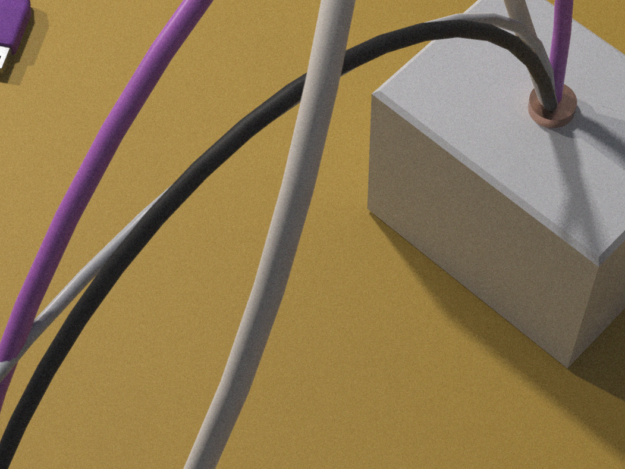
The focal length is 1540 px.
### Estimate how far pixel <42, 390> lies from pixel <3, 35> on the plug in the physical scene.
32 centimetres

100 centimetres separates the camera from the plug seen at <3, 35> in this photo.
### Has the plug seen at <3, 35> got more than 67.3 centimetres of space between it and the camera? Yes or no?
Yes

